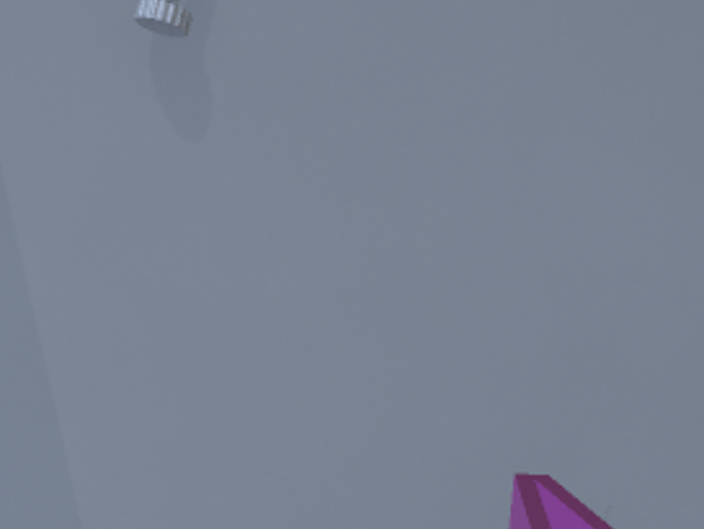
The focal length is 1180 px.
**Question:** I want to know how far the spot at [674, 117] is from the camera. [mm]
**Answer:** 160 millimeters or so.

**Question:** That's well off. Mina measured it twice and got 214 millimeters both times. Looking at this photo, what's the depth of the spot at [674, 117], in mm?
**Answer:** The stated value is 214 millimeters.

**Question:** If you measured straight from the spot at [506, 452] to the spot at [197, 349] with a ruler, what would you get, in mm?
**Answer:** 57 millimeters

